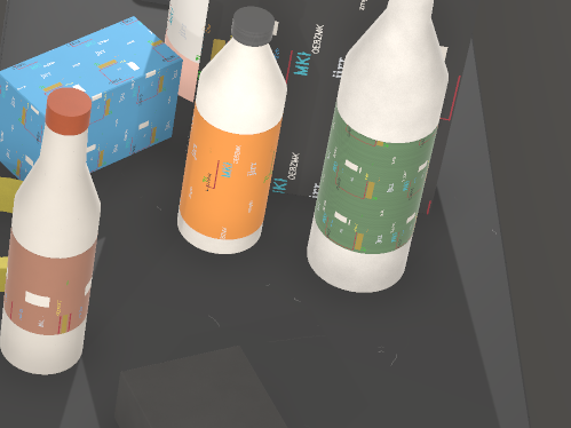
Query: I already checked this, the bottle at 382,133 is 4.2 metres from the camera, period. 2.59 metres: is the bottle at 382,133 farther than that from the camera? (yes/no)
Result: Yes.
